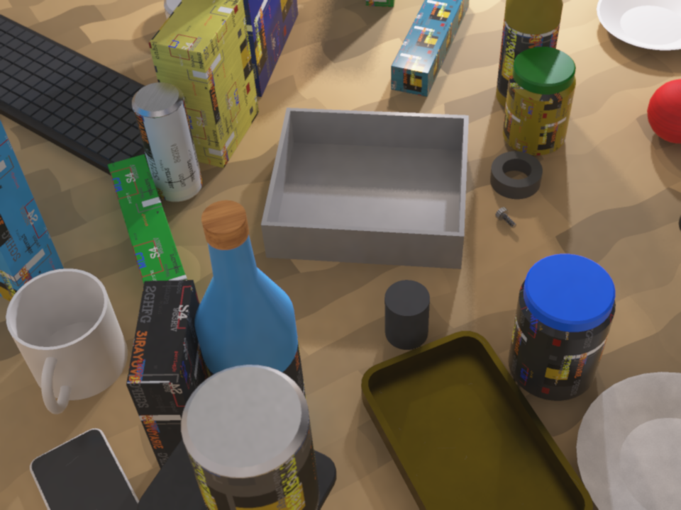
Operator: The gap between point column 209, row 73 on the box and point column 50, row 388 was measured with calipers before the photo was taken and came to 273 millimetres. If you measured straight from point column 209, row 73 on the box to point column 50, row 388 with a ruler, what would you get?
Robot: 273 millimetres
